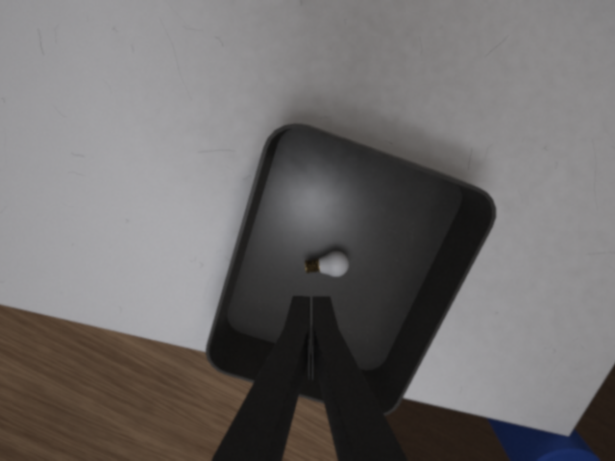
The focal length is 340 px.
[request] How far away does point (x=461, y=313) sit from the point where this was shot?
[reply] roughly 0.357 meters
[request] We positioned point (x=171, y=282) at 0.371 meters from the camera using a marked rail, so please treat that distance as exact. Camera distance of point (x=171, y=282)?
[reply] 0.371 meters
